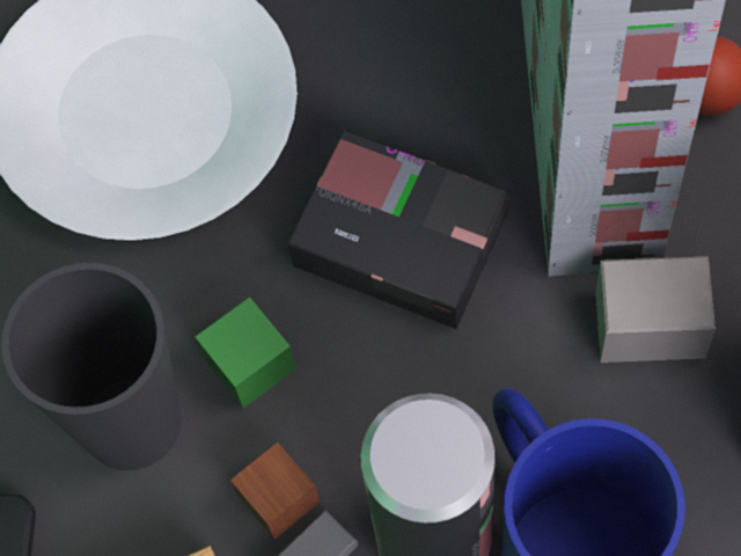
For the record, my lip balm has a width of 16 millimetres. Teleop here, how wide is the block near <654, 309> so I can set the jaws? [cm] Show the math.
Depth: about 84.3 cm
Edge pixels: (597, 311), (712, 307)
Size in the image = sqrt((712 - 597)^2 + (311 - 307)^2) = 115 px
Focal length: about 1820 px
Real size = depth * size in the image / focal length = 84.3 * 115 / 1820 = 5.3 cm
